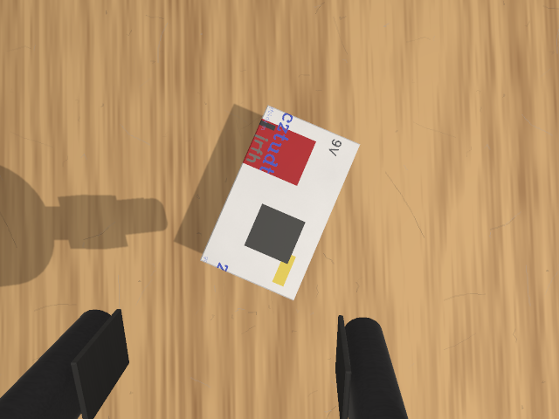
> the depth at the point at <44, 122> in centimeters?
31.2 centimeters
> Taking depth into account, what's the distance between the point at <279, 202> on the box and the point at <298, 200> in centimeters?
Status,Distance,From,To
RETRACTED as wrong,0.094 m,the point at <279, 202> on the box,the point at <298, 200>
1.3 centimeters
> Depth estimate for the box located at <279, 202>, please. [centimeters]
26 centimeters
